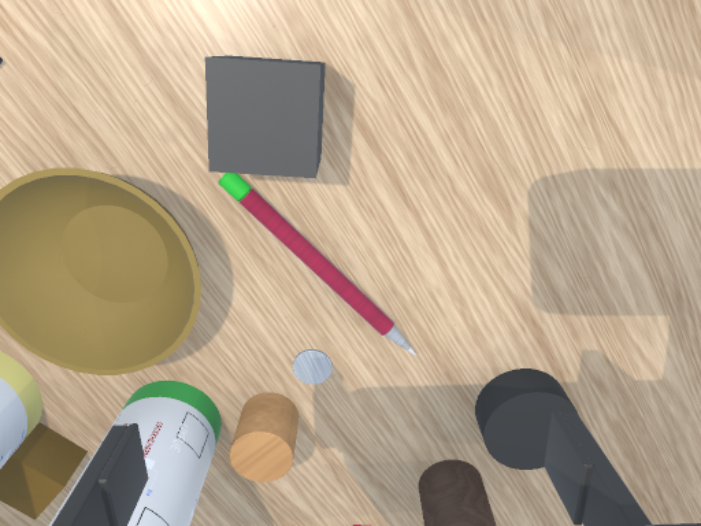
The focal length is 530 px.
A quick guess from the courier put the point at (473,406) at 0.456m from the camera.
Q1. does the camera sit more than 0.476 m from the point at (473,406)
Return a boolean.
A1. False

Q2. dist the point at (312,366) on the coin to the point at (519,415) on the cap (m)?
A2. 0.111 m

